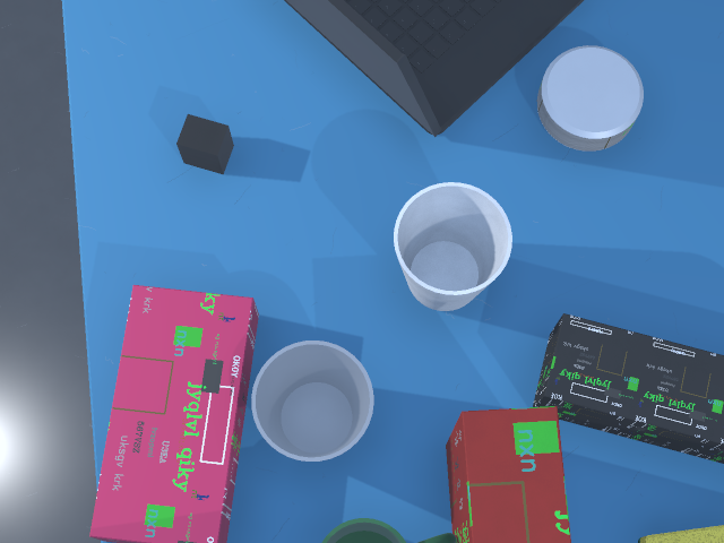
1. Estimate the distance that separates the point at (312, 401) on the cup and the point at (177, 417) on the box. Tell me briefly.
roughly 11.3 cm
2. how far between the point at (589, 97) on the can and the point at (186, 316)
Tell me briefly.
~37.6 cm
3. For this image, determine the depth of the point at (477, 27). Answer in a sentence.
I'd say 101.5 cm.
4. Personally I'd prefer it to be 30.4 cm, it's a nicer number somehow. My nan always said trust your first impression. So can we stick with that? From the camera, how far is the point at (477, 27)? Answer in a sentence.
The point at (477, 27) sits about 101.5 cm away.
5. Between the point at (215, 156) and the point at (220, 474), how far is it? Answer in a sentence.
It comes to 25.9 cm.
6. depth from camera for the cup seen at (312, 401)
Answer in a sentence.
The camera is 93 cm from the cup seen at (312, 401).
